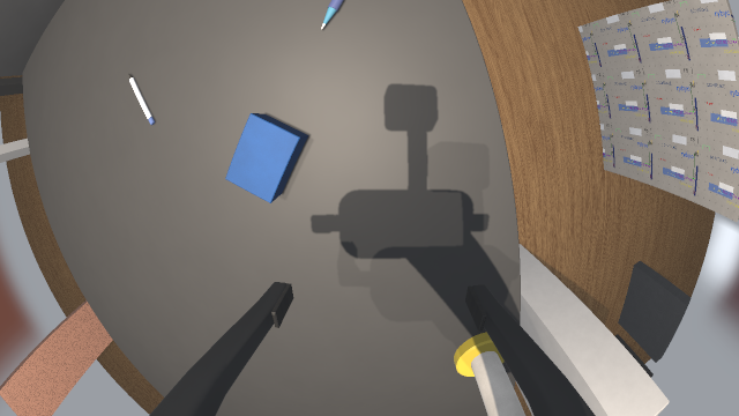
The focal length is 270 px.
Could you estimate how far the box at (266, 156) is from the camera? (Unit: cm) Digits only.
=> 22.2
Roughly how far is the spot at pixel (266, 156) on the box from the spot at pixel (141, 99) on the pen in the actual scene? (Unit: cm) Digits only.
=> 20.9
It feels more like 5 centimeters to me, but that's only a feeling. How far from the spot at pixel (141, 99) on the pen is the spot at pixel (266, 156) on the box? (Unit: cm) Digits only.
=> 20.9
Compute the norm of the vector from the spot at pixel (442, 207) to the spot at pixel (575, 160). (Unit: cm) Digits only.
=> 143.3
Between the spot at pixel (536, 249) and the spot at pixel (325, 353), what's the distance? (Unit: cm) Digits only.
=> 143.9
